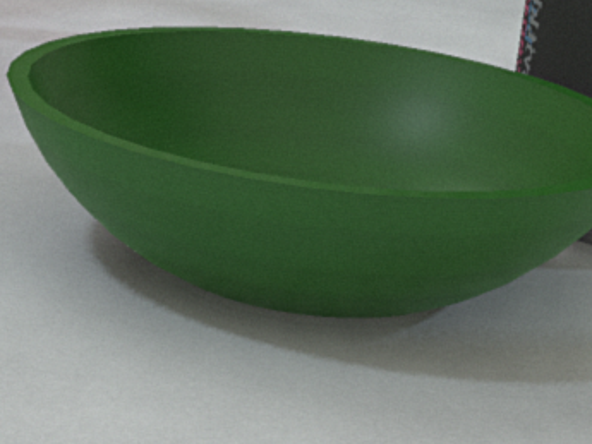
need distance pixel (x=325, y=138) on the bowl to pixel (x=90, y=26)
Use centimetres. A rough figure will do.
They're about 12 cm apart.

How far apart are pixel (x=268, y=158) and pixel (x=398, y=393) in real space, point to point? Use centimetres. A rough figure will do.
Around 8 cm.

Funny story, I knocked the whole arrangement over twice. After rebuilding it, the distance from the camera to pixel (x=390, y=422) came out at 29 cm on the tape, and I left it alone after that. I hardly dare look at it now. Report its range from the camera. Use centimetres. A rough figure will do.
29 cm, as you mentioned.

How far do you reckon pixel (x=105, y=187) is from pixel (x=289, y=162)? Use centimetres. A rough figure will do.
7 cm

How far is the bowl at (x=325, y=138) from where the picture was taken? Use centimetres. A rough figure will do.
It's 37 cm away.

